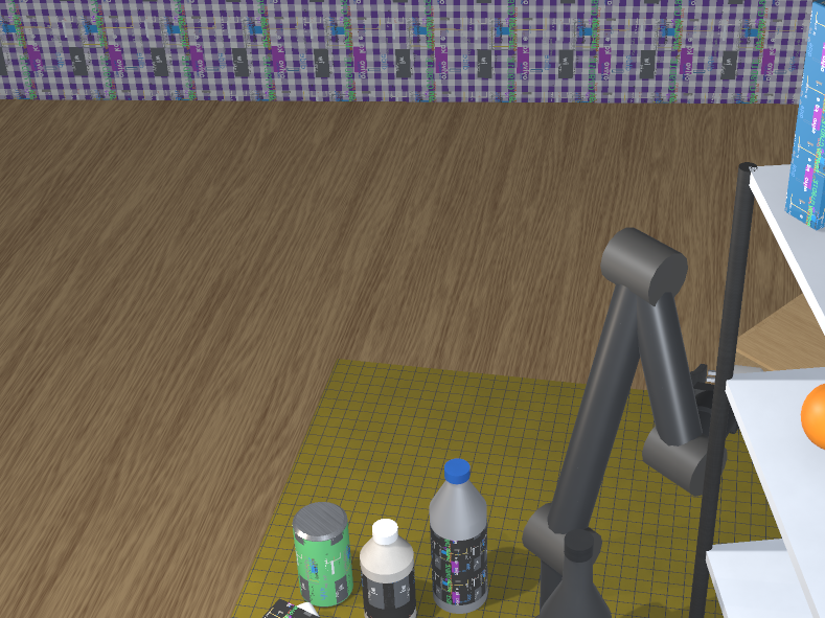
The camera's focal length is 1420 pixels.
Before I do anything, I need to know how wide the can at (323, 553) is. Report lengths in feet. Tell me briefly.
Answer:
Approximately 0.2 ft.
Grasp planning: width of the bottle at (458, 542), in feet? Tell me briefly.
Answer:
Something like 0.2 ft.
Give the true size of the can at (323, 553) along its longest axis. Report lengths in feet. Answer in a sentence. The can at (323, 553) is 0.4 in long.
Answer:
It looks closer to 0.4 ft, so I'd double-check that 0.4 in.
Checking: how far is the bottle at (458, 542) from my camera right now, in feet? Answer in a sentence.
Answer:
The camera is 5.5 ft from the bottle at (458, 542).
